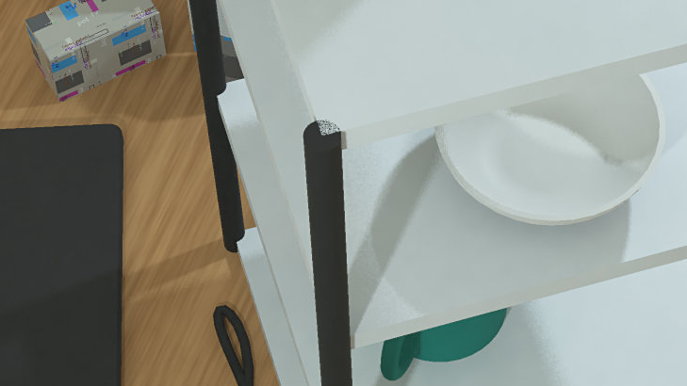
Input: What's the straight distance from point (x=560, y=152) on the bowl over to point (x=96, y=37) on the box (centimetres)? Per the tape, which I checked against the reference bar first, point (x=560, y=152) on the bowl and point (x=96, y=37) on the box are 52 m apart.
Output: It looks closer to 52.2 centimeters, so I'd double-check that 52 m.
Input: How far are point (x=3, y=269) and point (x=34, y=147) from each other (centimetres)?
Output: ~10 centimeters
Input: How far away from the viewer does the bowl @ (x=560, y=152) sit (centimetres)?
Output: ~102.4 centimeters
